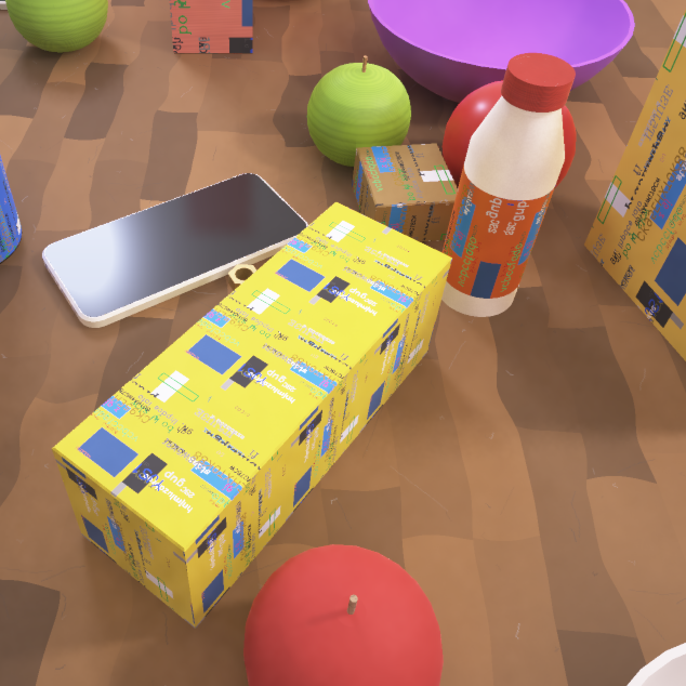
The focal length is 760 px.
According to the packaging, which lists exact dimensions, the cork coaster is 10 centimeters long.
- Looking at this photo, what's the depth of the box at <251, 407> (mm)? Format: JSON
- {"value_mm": 299}
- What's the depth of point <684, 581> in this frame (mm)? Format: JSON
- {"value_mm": 348}
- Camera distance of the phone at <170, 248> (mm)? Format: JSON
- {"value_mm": 446}
